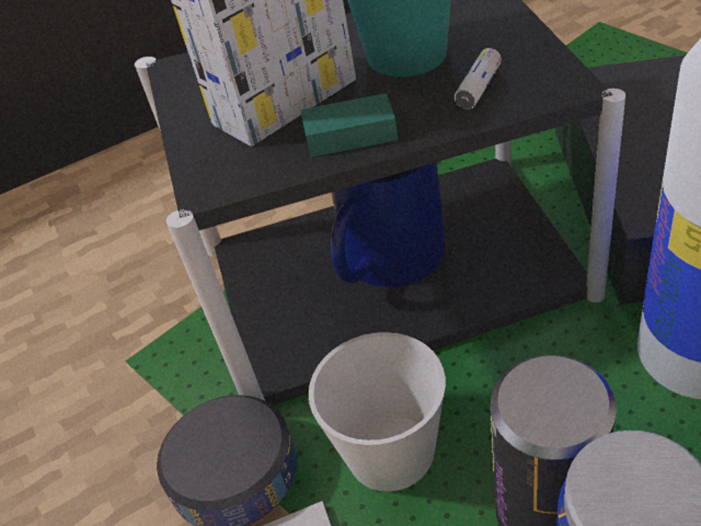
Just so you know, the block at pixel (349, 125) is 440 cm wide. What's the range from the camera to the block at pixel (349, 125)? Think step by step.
440 cm can't be right, so I'll go by the picture.
Real span ≈ 3.1 cm
Opposite edges: (345, 100), (354, 148)
Apparent span = √((354 - 345)² + (148 - 100)²) = 49 px
Focal length ≈ 810 px
Depth = focal length · real span / apparent span = 810 · 3.1 / 49 = 51.2 cm
